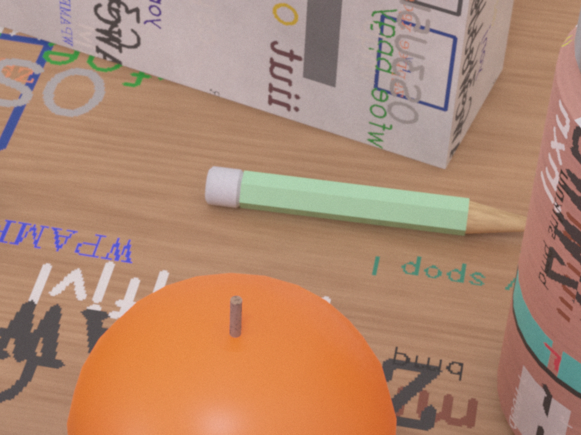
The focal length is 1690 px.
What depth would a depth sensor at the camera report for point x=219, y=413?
343 mm.
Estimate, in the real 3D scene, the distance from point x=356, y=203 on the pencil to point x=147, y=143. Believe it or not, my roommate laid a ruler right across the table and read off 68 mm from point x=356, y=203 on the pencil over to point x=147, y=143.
68 mm.
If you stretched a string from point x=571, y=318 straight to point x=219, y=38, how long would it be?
164 mm.
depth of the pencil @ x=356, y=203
465 mm.
